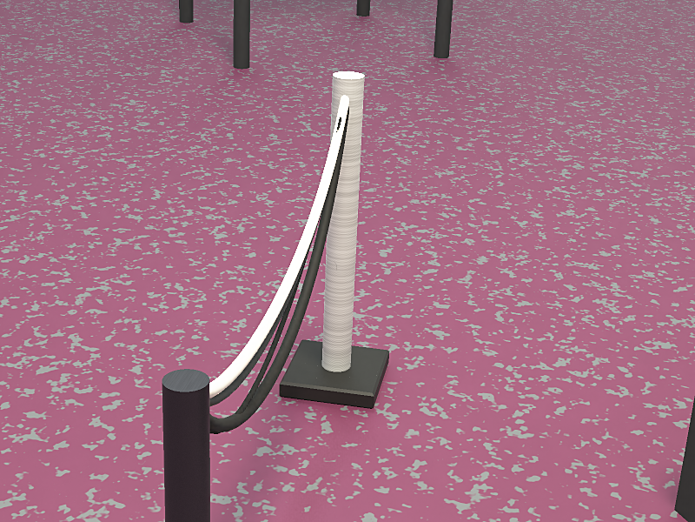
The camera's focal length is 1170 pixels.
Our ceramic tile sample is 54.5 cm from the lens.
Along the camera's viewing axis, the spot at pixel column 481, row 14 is 253.2 cm out.
